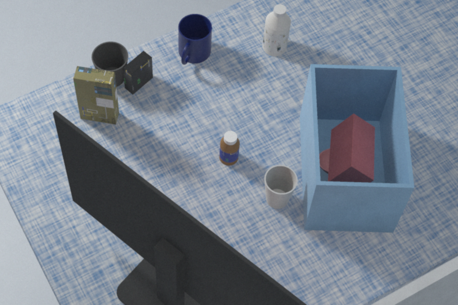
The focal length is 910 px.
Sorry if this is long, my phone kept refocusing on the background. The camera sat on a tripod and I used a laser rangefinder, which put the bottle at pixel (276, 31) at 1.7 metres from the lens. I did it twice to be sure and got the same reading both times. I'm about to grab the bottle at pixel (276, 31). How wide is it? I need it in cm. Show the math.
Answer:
Depth ~ 170.0 cm (given)
Edges: (264, 28), (289, 32)
Span in the image = sqrt((289 - 264)**2 + (32 - 28)**2) = 25 px
Actual span = depth * span in the image / focal length = 170.0 * 25 / 910 = 4.7 cm
